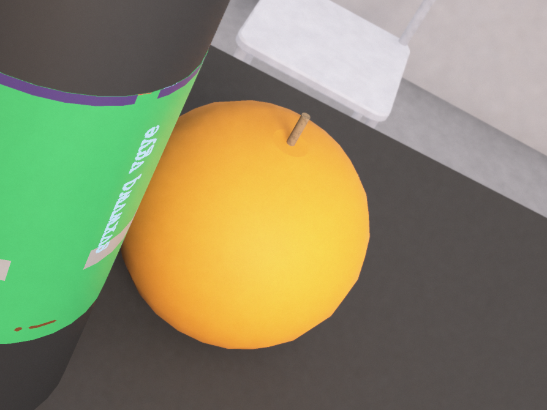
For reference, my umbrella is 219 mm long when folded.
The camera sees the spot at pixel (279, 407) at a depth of 267 mm.
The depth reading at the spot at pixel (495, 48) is 3188 mm.
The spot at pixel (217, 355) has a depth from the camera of 271 mm.
